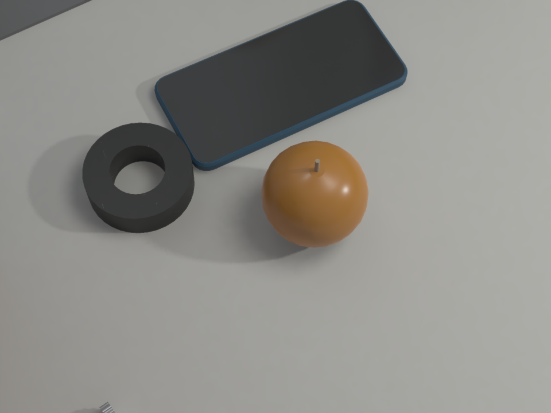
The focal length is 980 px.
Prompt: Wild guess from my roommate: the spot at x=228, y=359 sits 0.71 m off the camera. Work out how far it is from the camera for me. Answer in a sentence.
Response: The distance from the camera to the spot at x=228, y=359 is 0.53 m.

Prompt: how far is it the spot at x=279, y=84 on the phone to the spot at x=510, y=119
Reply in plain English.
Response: Straight-line distance, the spot at x=279, y=84 on the phone to the spot at x=510, y=119: 0.144 m.

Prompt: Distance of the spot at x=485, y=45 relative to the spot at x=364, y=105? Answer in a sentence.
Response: The Euclidean distance from the spot at x=364, y=105 to the spot at x=485, y=45 measures 0.091 m.

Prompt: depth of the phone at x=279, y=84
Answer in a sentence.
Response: The camera is separated from the phone at x=279, y=84 by 0.6 m.

